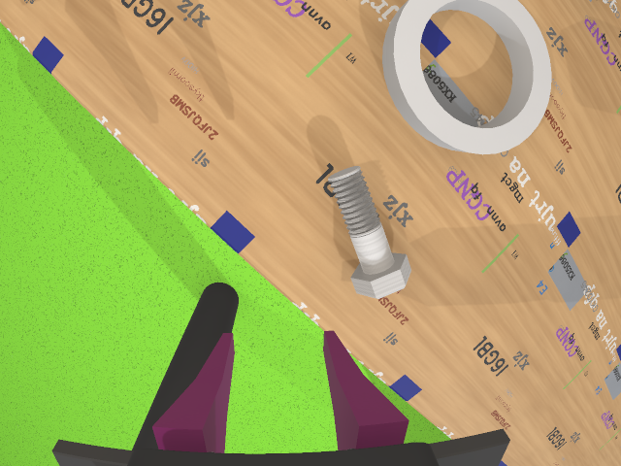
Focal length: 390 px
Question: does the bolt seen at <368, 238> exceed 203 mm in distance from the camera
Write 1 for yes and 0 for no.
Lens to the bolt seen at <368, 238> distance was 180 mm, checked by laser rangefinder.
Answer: 0

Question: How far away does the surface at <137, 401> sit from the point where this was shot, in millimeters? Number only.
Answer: 817

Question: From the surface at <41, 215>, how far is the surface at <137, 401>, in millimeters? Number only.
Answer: 496

